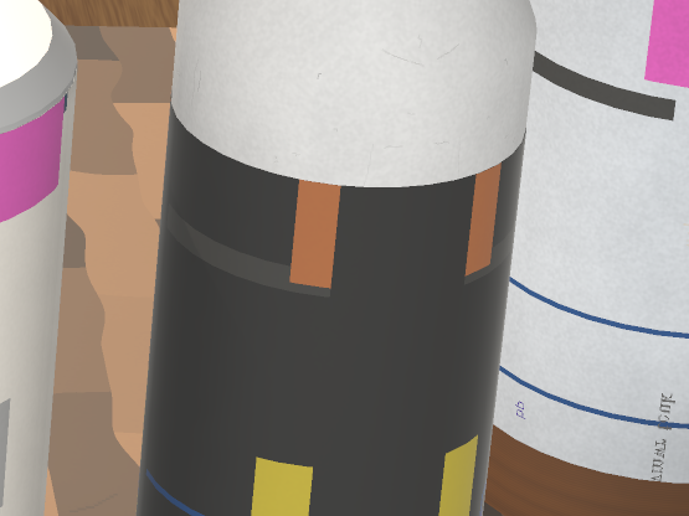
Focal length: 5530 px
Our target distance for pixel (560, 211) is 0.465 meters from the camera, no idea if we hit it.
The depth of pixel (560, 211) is 0.907 meters.
